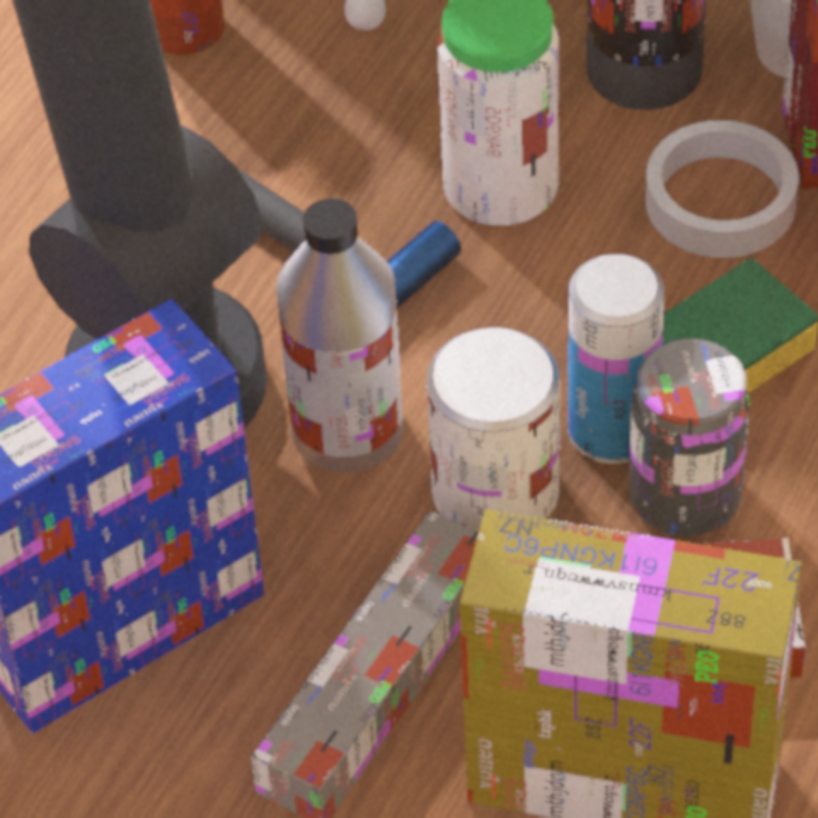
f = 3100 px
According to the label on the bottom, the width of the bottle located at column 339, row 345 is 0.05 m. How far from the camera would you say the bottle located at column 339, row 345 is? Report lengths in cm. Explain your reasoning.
Real span = 5.0 cm (from the question)
Endpoints: (281, 338), (395, 331)
Apparent span = sqrt((395 - 281)^2 + (338 - 331)^2) = 114 px
Distance = focal length * real span / apparent span = 3100 * 5.0 / 114 = 136.0 cm
